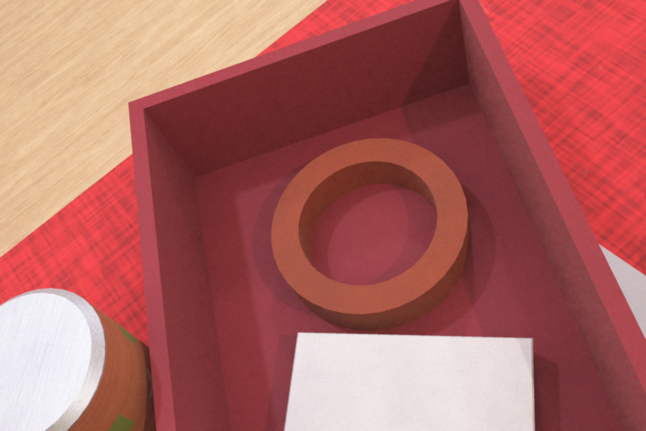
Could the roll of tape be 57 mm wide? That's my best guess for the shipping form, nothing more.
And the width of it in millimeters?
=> 106 millimeters
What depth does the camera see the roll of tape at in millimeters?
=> 418 millimeters
